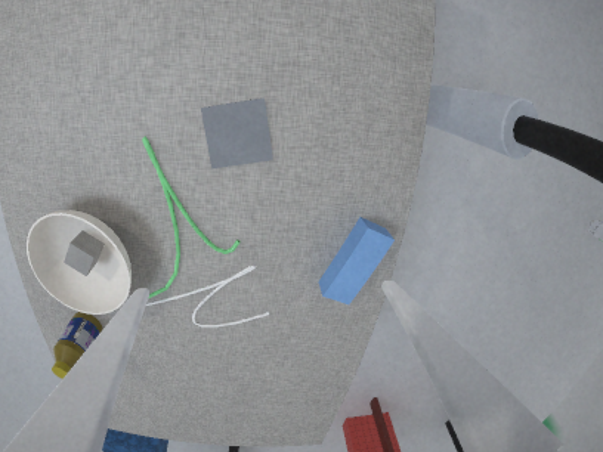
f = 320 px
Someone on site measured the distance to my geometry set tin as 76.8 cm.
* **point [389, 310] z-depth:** 150.2 cm
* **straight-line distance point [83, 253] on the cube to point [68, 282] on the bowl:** 8.8 cm
